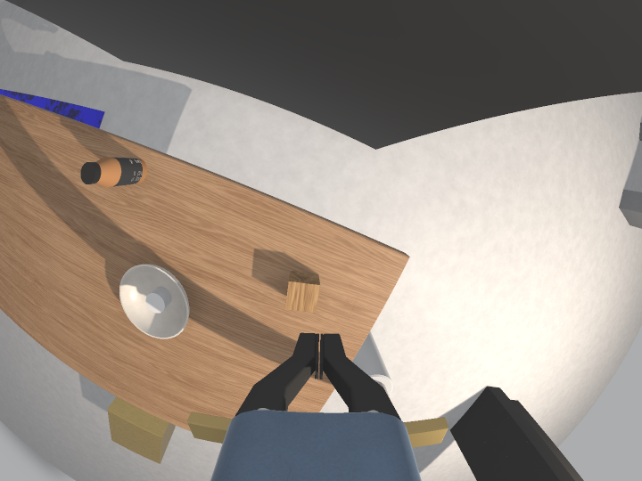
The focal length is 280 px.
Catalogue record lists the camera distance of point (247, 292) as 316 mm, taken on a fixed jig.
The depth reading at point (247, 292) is 316 mm.
